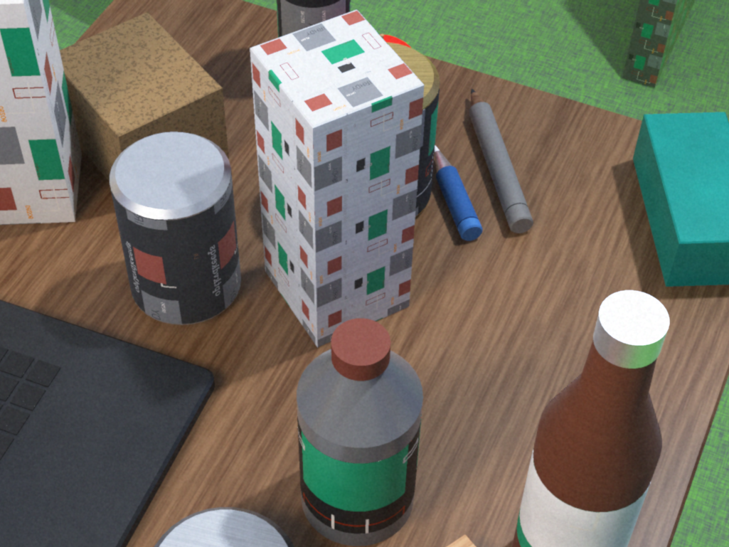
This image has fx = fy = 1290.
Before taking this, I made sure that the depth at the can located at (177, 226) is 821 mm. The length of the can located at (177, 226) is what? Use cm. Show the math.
Depth = 82.1 cm (given)
Endpoints: (161, 133), (199, 322)
Size in the image = √((199 - 161)² + (322 - 133)²) = 193 px
True size = depth · size in the image / focal length = 82.1 · 193 / 1290 = 12.3 cm
